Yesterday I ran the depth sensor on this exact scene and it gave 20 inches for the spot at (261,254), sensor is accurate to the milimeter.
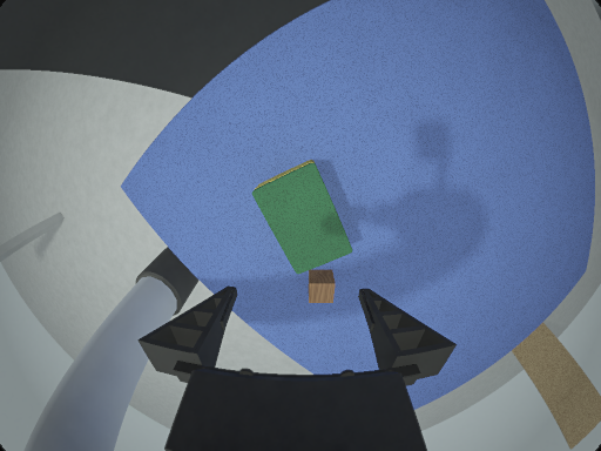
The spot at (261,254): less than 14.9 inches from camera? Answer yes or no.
no

